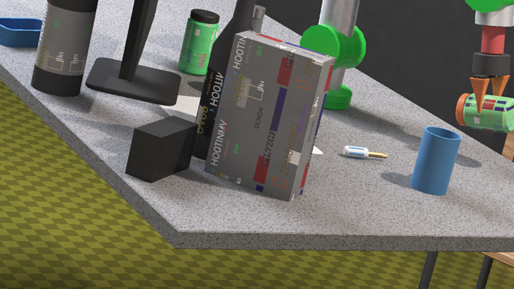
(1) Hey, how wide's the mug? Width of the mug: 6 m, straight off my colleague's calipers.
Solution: It looks closer to 6 cm, so I'd double-check that 6 m.
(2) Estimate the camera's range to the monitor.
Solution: 277 cm.
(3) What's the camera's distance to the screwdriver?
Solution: 260 cm.
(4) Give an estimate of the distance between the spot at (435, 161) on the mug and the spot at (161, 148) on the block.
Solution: 52 cm.
